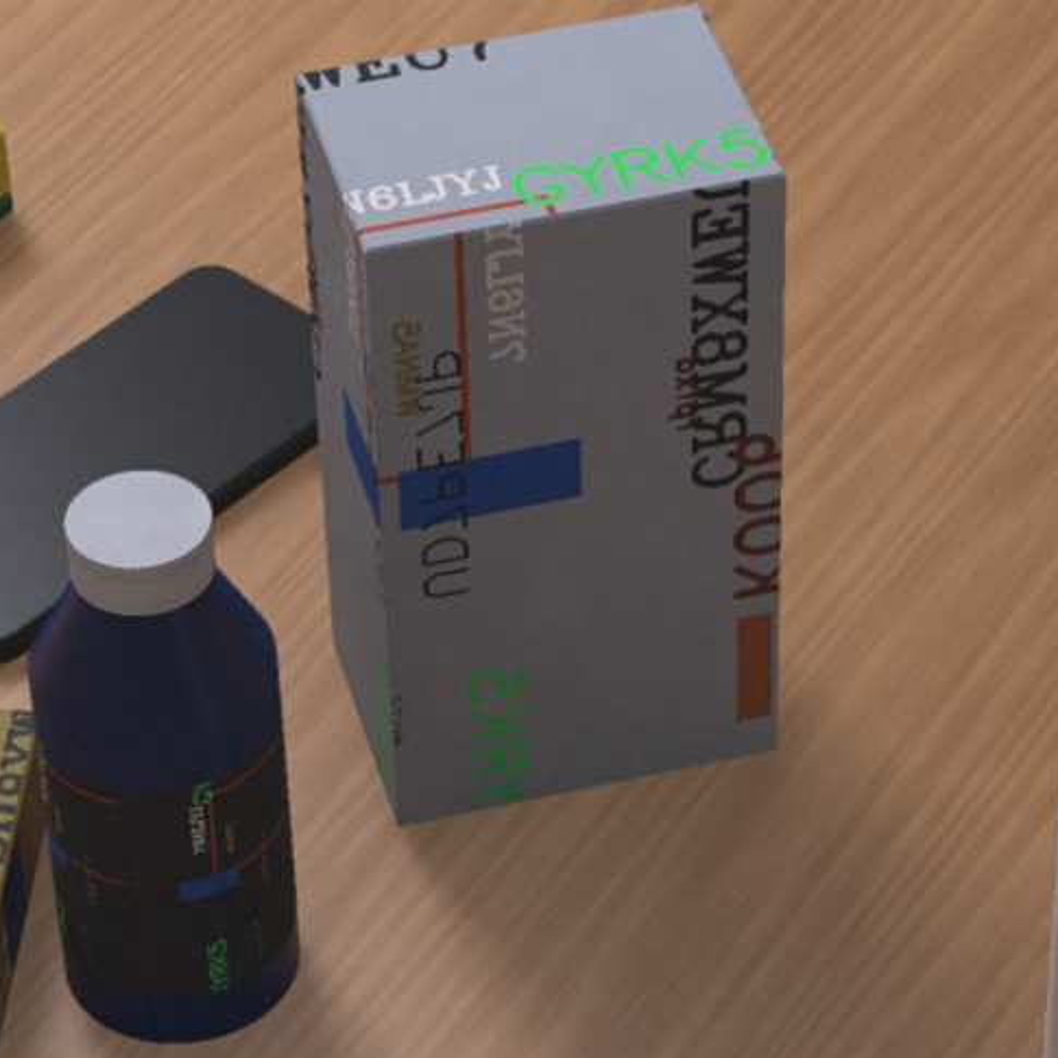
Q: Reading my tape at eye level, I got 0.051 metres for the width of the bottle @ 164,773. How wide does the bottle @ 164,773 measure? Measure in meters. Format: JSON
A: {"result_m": 0.051}
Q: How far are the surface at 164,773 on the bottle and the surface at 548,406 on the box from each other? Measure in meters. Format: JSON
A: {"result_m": 0.114}
